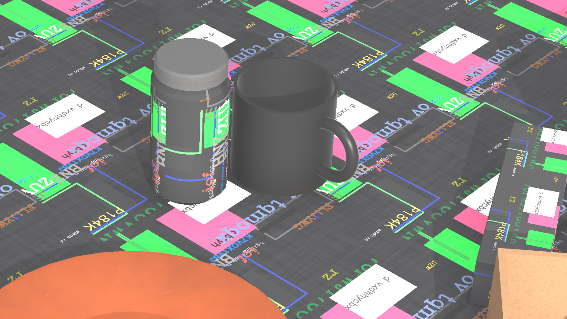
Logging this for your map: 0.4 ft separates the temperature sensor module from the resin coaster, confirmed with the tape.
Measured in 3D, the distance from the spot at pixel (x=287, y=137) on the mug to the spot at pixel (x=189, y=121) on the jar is 0.3 ft.
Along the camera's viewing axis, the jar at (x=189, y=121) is 4.2 ft out.
